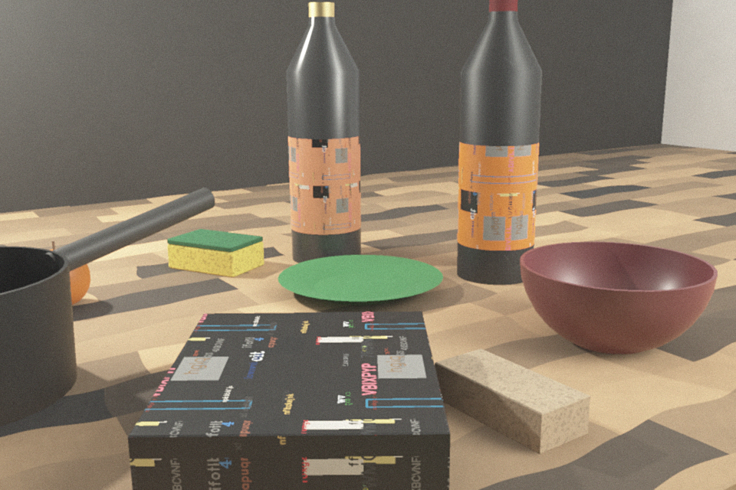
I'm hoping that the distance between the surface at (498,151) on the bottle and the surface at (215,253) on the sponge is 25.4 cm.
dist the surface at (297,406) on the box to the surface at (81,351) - 32.2 cm
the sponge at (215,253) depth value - 89.9 cm
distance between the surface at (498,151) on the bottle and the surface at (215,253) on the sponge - 34.4 cm
